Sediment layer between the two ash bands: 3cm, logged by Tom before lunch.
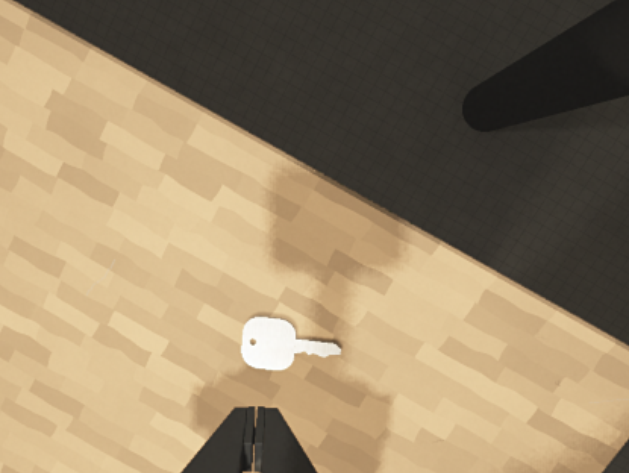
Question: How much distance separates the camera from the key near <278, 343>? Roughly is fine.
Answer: 26cm.

